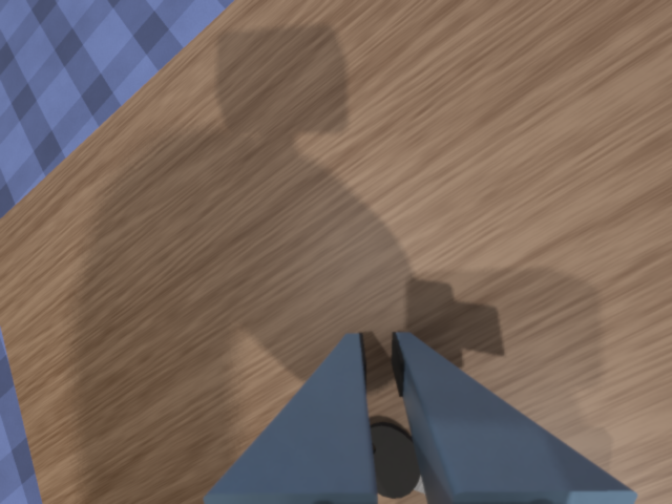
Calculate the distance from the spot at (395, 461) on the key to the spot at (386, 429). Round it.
Around 0.01 m.

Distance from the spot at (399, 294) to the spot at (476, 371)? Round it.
roughly 0.03 m

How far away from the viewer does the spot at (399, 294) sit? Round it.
I'd say 0.1 m.

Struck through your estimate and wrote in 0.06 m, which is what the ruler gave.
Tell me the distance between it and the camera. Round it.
The stated value is 0.06 m.

